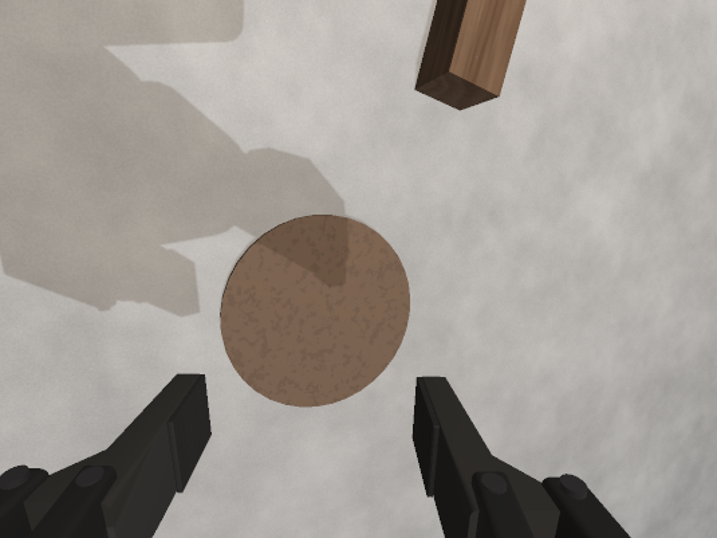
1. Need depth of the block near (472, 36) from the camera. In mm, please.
166 millimeters
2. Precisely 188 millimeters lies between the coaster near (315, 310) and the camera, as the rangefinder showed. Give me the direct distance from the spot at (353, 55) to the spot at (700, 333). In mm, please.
383 millimeters
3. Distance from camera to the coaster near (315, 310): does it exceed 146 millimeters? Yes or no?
yes
